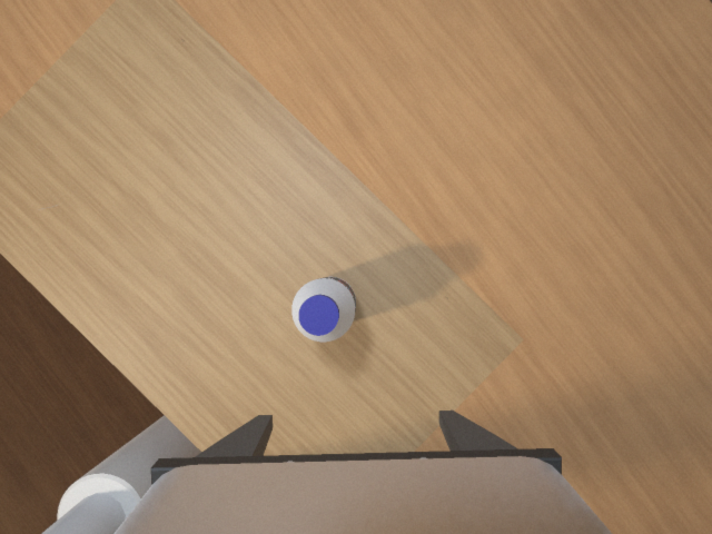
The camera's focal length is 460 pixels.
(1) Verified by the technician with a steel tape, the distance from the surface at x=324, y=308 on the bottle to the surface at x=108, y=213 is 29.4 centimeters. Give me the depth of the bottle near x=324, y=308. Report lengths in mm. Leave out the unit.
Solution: 341
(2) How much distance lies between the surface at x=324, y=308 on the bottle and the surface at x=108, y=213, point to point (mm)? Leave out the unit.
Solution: 294
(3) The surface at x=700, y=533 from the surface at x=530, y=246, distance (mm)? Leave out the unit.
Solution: 348
